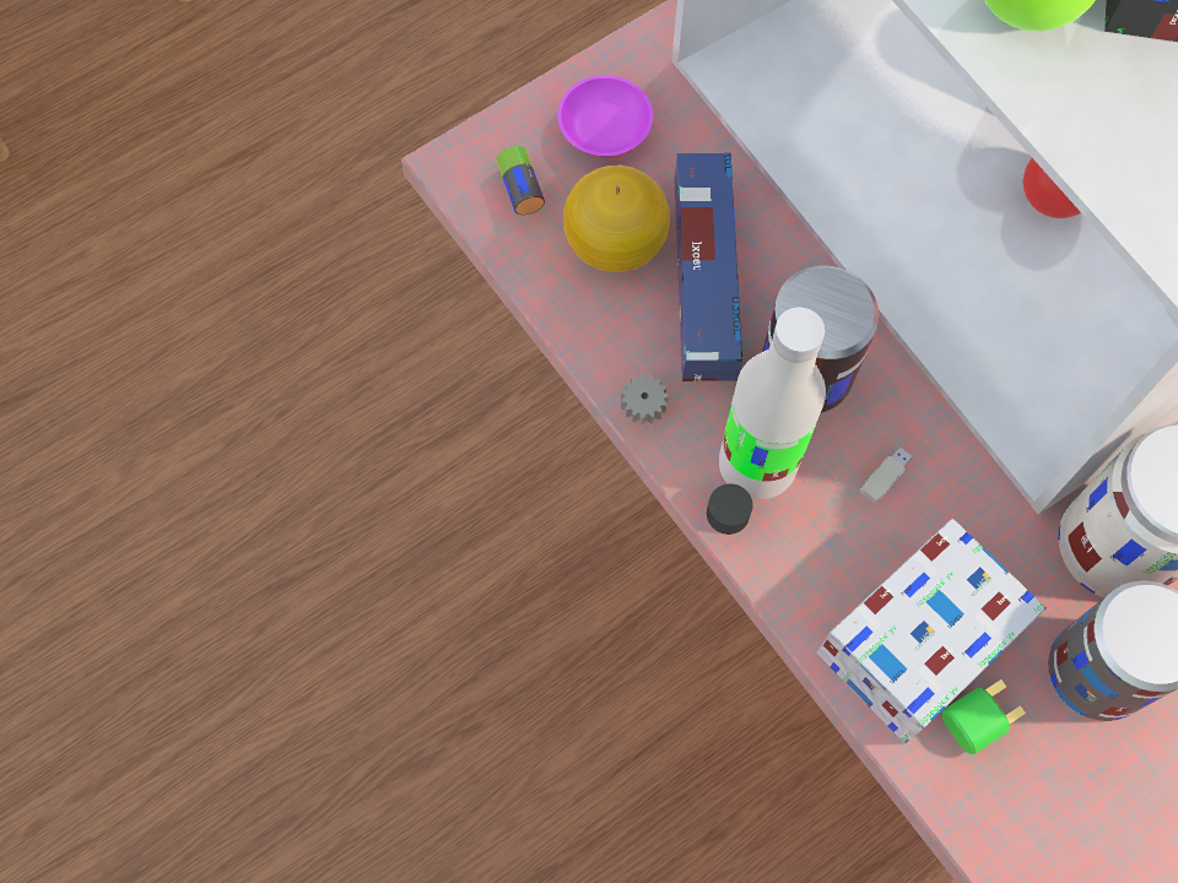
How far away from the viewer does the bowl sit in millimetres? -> It's about 1218 millimeters away.
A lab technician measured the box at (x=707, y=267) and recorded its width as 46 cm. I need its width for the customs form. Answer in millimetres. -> It looks closer to 46 millimeters, so I'd double-check that 46 cm.
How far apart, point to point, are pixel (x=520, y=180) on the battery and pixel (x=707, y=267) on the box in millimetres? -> I'd say 169 millimeters.
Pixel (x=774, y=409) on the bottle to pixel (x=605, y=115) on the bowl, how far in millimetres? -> It comes to 379 millimeters.
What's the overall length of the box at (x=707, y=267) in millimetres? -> Probably 187 millimeters.
